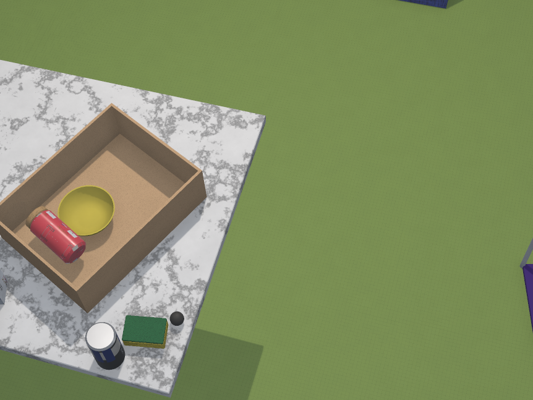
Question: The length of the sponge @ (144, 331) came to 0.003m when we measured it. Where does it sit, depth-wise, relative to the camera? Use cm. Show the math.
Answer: 0.003m can't be right, so I'll go by the picture.
Real size ≈ 9.5 cm
Endpoints: (123, 330), (166, 333)
Size in pixels = √((166 − 123)² + (333 − 330)²) = 43 px
Focal length ≈ 930 px
Distance from the camera = focal length × real size ÷ size in pixels = 930 × 9.5 ÷ 43 = 205.5 cm
